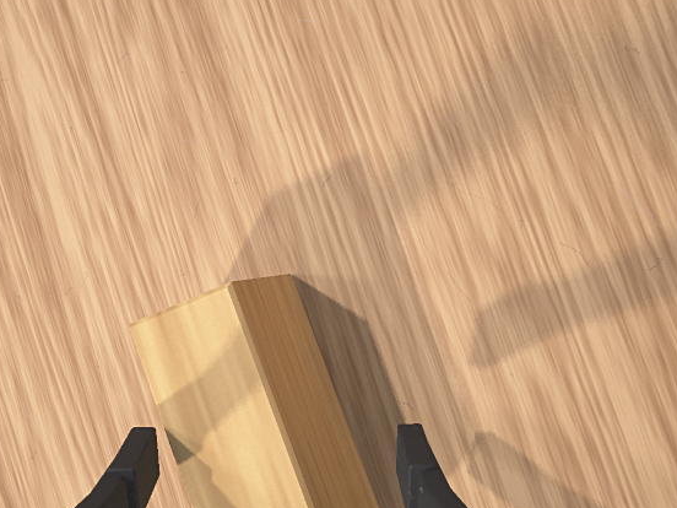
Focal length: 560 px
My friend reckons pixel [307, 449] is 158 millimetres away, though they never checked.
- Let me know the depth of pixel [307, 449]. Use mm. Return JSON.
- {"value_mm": 153}
